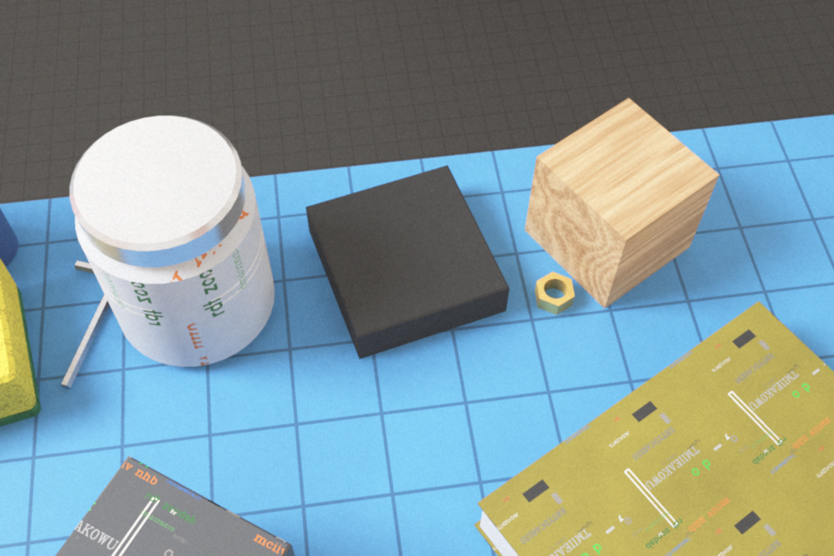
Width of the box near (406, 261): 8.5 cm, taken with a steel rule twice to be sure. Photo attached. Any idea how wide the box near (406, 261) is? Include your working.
Real span = 8.5 cm (from the question)
There's nothing to calculate: the width is 8.5 cm.
